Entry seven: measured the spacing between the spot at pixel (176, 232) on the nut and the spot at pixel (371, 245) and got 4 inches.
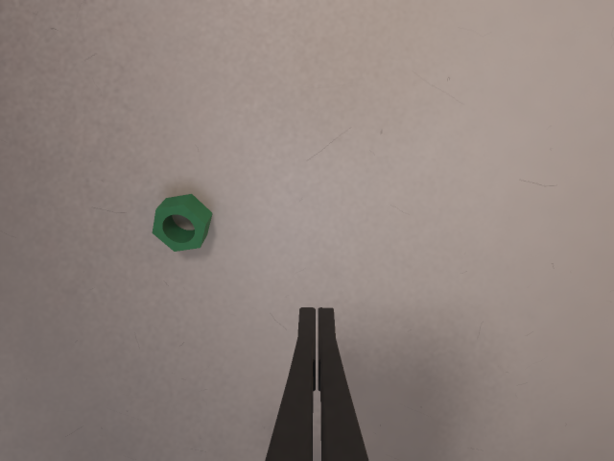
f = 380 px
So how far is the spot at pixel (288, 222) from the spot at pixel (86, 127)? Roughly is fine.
4 inches
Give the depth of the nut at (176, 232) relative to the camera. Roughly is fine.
8 inches
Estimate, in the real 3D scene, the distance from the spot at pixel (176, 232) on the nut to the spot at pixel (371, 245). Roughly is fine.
4 inches
